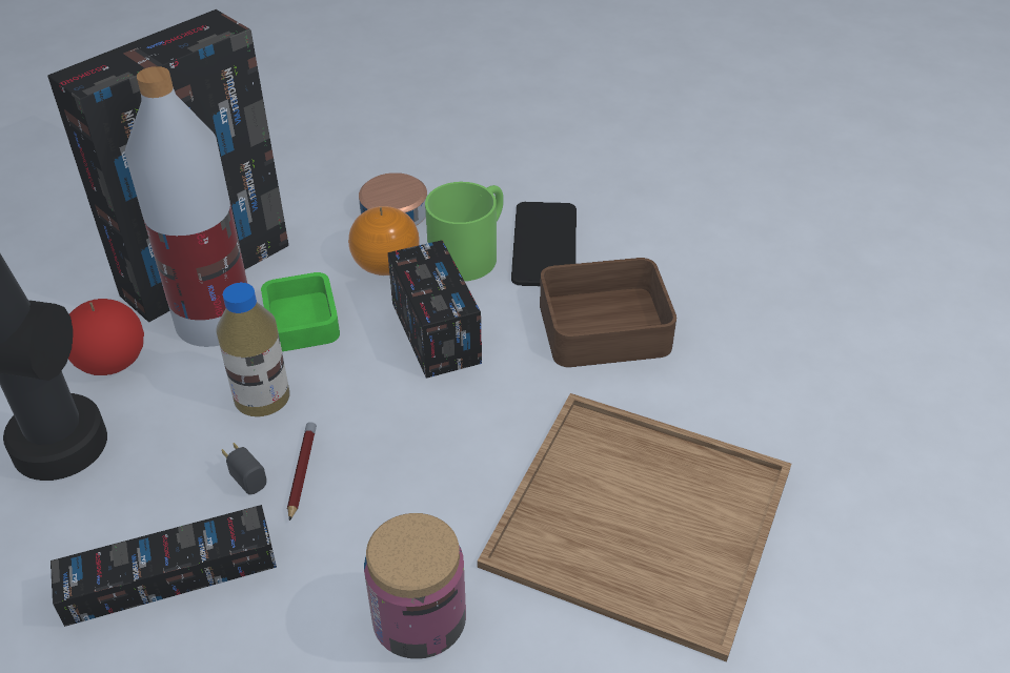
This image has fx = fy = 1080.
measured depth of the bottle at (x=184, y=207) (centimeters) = 106
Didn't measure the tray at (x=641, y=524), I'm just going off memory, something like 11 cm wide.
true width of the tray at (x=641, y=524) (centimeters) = 23
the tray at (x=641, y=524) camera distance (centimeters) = 101
